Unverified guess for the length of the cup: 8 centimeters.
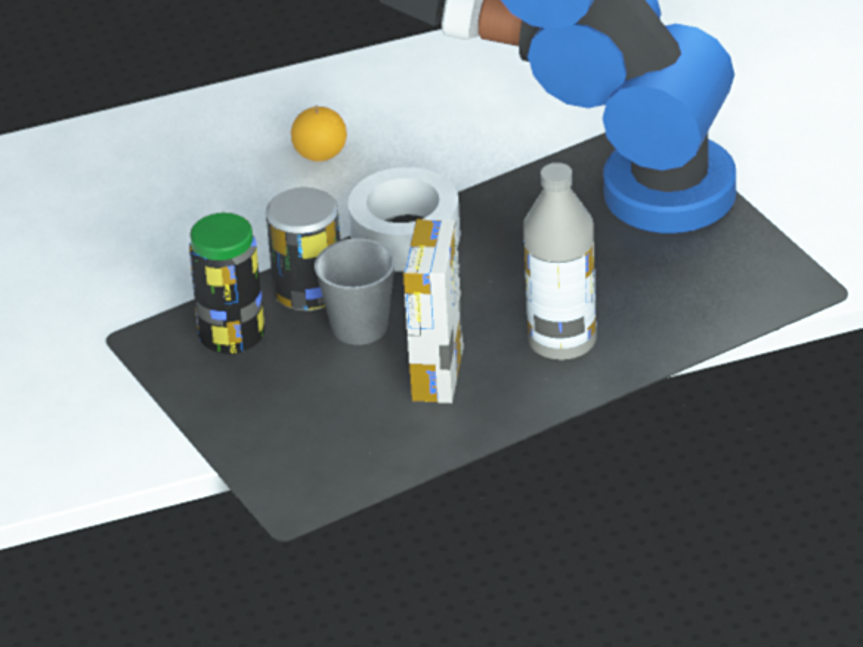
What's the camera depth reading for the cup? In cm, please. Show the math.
Actual size ≈ 10.6 cm
Edges: (354, 240), (354, 343)
Apparent size = 343 − 240 = 103 px
Focal length ≈ 3980 px
Distance from the camera = focal length × actual size ÷ apparent size = 3980 × 10.6 ÷ 103 = 409.6 cm
